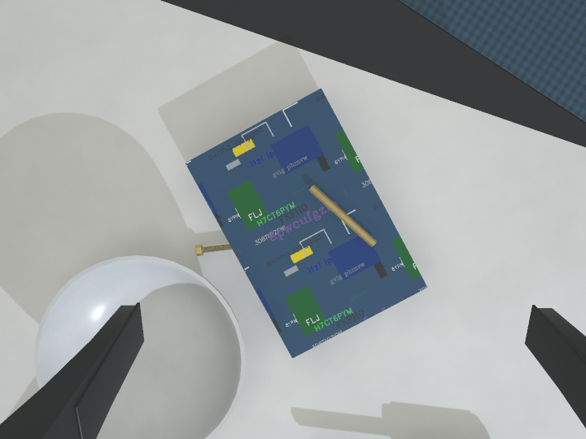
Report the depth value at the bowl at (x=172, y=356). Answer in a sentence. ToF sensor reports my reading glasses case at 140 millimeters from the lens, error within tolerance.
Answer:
The z-distance from the camera to the bowl at (x=172, y=356) is 395 millimeters.
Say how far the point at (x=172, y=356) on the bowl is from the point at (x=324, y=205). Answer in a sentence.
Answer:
In the real scene, the point at (x=172, y=356) on the bowl and the point at (x=324, y=205) are separated by 174 millimeters, point to point.
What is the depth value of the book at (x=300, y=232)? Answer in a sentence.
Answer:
The camera is separated from the book at (x=300, y=232) by 371 millimeters.
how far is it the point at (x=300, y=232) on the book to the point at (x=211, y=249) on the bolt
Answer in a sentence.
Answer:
A string stretched from the point at (x=300, y=232) on the book to the point at (x=211, y=249) on the bolt would measure 75 millimeters.
